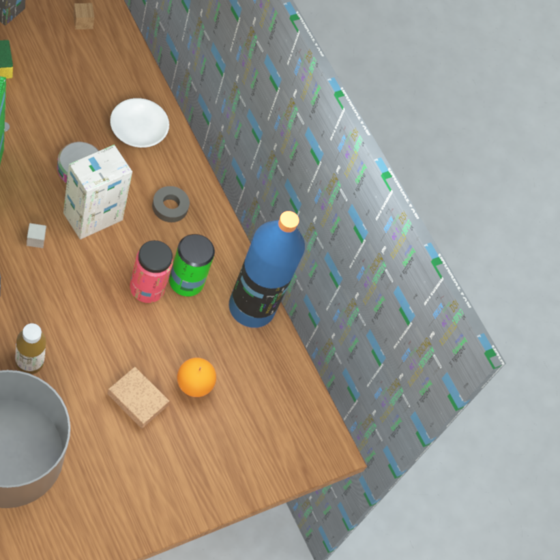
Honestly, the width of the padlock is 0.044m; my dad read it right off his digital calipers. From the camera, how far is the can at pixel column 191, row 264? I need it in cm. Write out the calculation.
Real size ≈ 6.5 cm
Endpoints: (174, 259), (209, 271)
Size in the image = √((209 − 174)² + (271 − 259)²) = 37 px
Focal length ≈ 1250 px
Depth = focal length × real size / size in the image = 1250 × 6.5 / 37 = 219.6 cm
